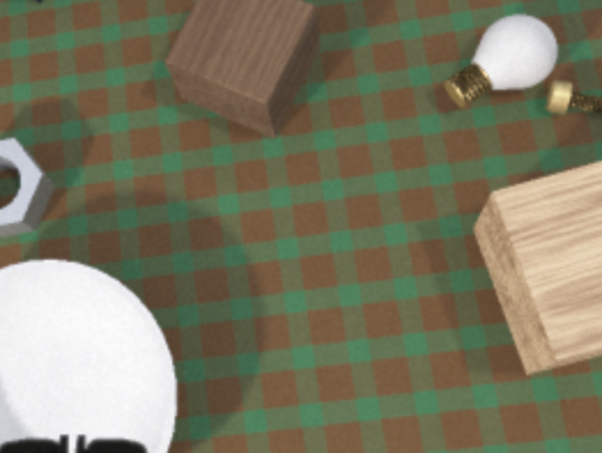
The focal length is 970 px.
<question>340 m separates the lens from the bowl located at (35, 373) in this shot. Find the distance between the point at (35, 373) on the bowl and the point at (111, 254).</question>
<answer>approx. 50 millimetres</answer>
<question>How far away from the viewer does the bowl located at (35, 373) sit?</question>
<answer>That 340 m doesn't fit this picture. I'd estimate 344 millimetres.</answer>
